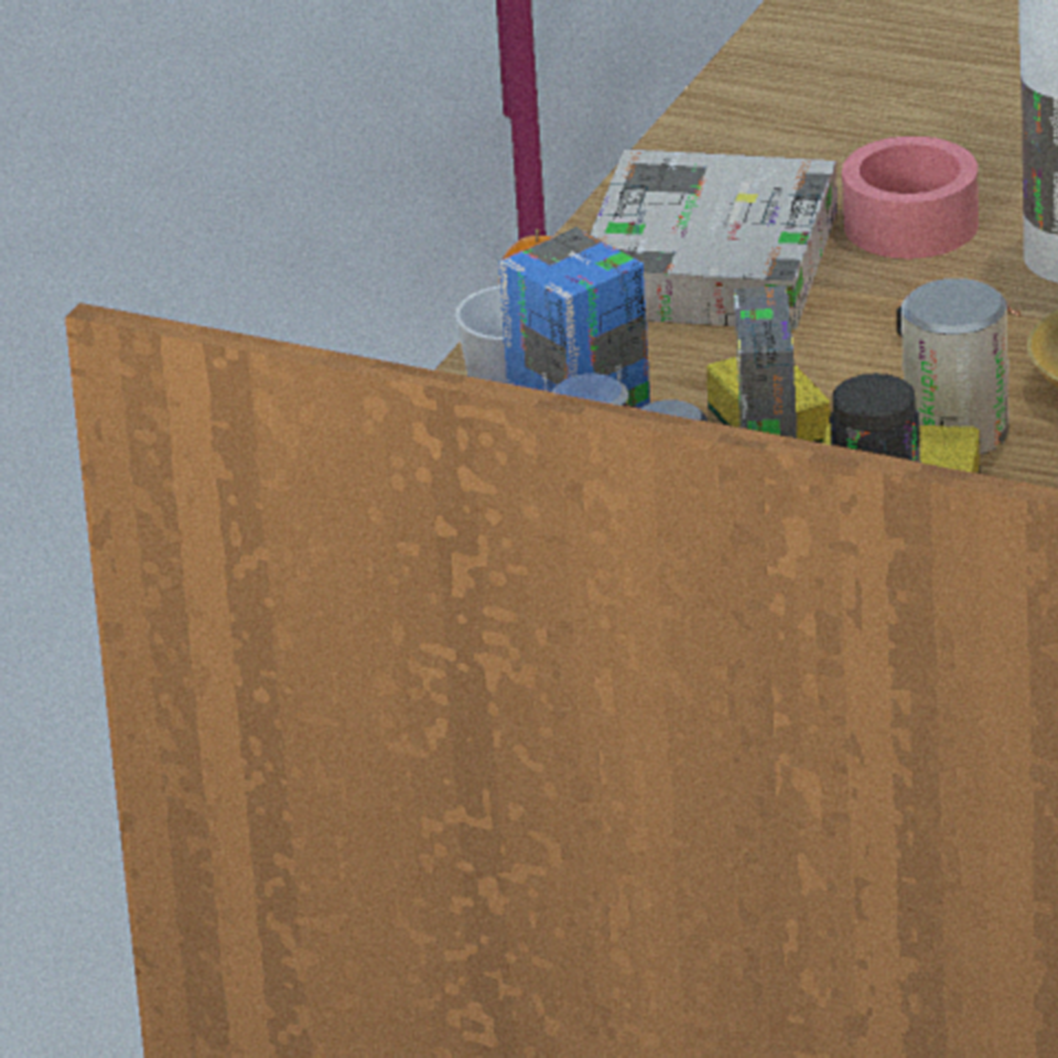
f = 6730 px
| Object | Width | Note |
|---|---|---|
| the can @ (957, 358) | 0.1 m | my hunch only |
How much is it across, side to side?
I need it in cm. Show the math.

Depth: about 472.9 cm
Opposite edges: (905, 368), (1006, 365)
Size in the image = sqrt((1006 - 905)^2 + (368 - 365)^2) = 101 px
True size = depth * size in the image / focal length = 472.9 * 101 / 6730 = 7.1 cm
